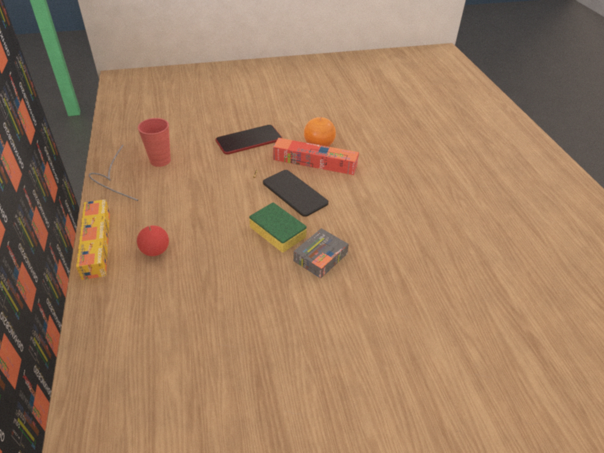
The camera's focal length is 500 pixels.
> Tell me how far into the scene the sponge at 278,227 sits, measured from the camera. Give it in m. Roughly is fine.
About 1 m.
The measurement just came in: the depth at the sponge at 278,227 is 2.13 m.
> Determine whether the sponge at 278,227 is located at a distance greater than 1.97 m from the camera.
Yes
